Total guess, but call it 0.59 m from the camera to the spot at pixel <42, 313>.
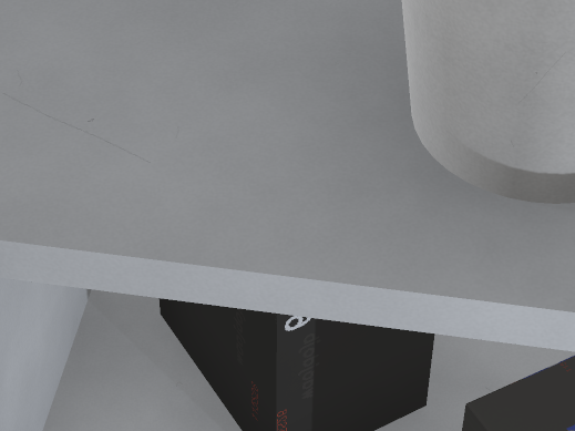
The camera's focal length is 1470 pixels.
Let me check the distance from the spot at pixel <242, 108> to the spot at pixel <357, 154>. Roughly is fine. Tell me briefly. Roughly 0.03 m in a straight line.
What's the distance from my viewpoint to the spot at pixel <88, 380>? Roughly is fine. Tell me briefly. Approximately 0.52 m.
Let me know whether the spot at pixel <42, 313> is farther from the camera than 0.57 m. No.
